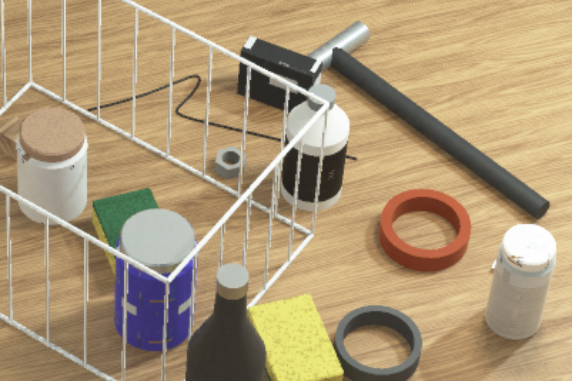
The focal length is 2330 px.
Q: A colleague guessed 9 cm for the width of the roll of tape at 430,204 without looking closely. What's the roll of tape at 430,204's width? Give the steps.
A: Depth ≈ 255.8 cm
Edge pixels: (380, 222), (468, 237)
Span in the image = √((468 - 380)² + (237 - 222)²) = 89 px
Real span = depth · span in the image / focal length = 255.8 · 89 / 2330 = 9.8 cm
